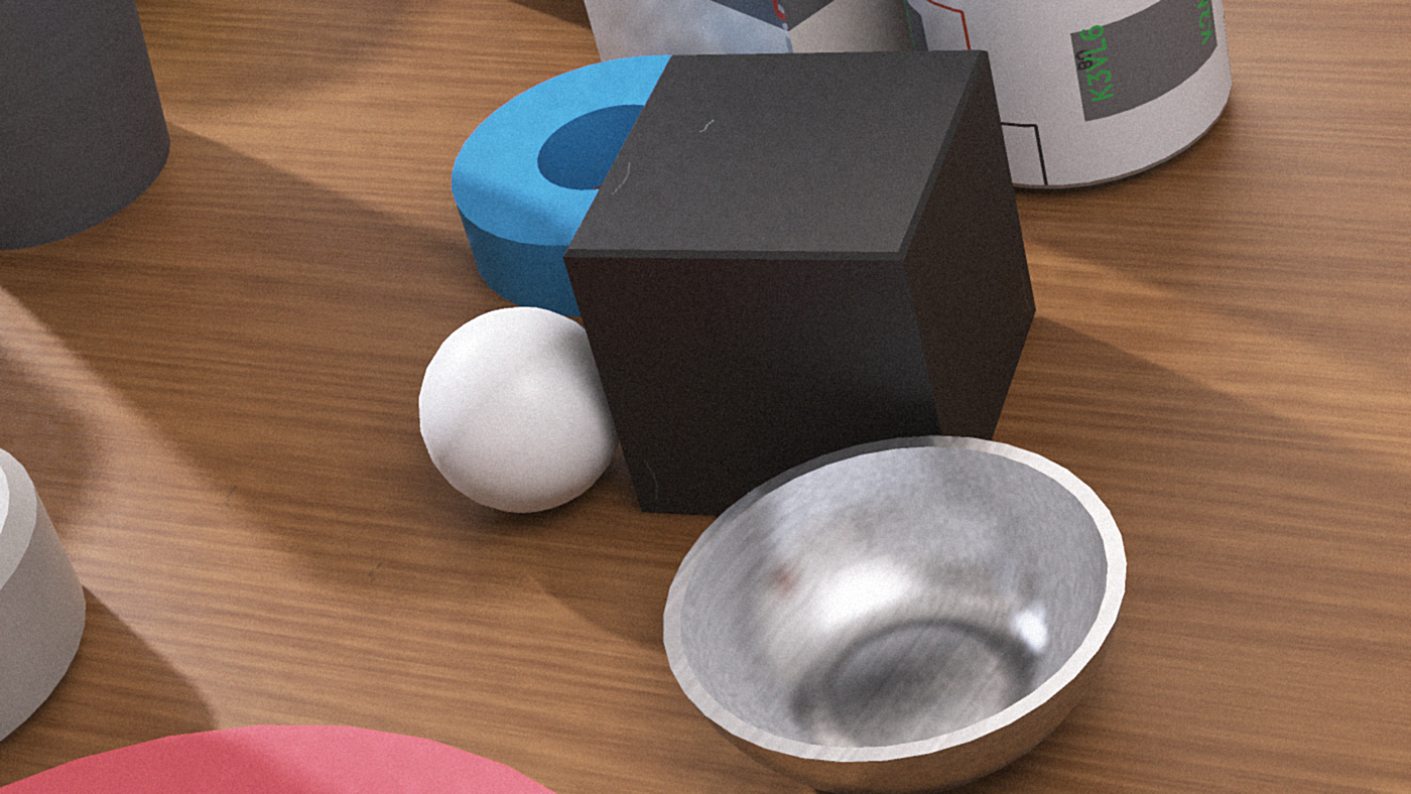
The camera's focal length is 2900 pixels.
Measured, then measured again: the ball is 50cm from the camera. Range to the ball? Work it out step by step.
Depth = 50.0 cm (as stated)
Answer: 50.0 cm
